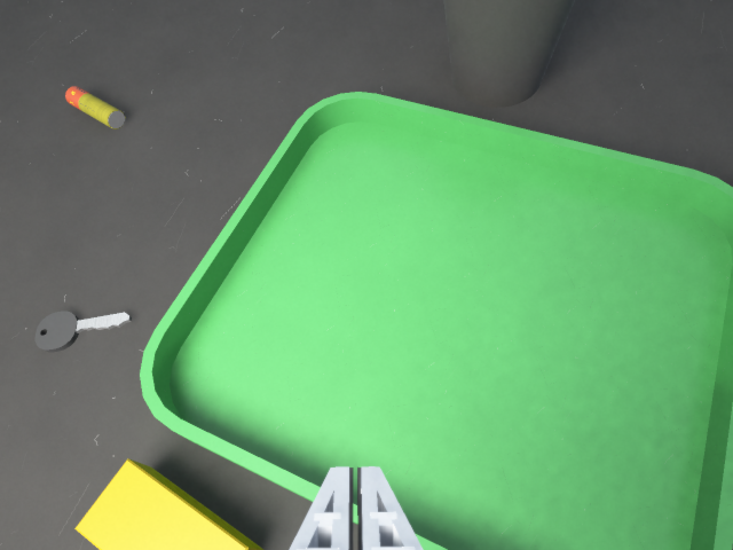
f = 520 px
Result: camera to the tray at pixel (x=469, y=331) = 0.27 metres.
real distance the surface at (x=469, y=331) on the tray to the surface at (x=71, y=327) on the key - 0.222 metres.
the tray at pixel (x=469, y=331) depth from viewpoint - 0.27 metres.
